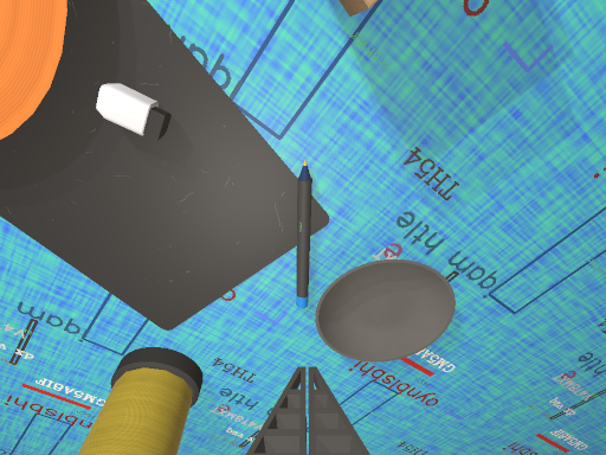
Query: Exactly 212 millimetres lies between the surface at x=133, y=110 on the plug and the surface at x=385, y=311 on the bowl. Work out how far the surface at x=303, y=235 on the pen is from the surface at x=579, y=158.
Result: 173 millimetres
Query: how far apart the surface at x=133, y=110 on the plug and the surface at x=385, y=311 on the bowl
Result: 212 millimetres
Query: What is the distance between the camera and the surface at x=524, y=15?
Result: 160 millimetres
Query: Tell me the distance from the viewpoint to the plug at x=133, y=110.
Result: 164 millimetres
